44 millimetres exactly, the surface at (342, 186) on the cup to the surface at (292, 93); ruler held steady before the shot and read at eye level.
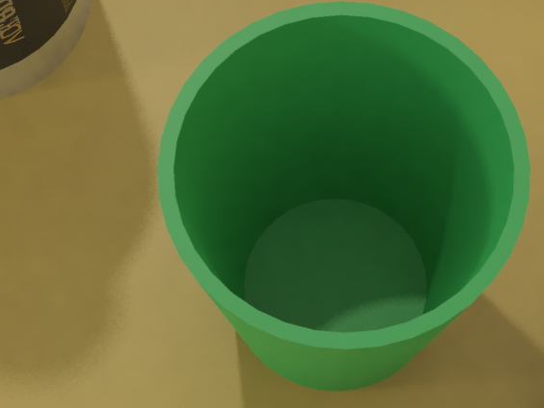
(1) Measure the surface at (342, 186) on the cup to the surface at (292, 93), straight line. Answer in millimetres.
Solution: 44 mm
